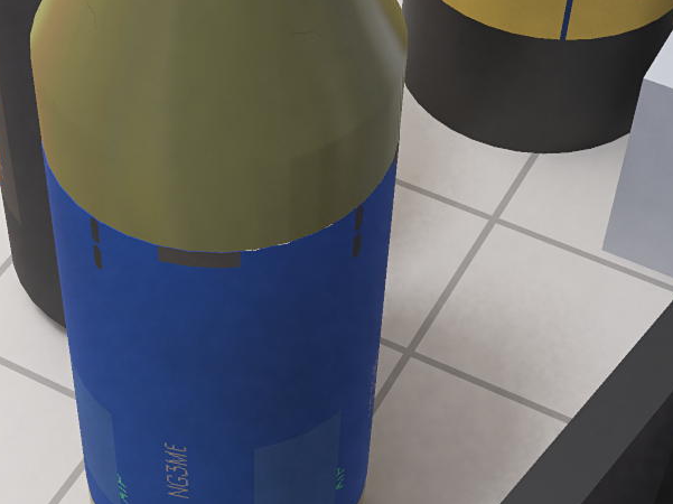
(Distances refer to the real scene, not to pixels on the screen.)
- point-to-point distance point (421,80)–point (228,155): 21 centimeters.
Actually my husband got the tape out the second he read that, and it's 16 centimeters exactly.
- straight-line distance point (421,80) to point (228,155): 16 centimeters.
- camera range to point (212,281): 20 centimeters.
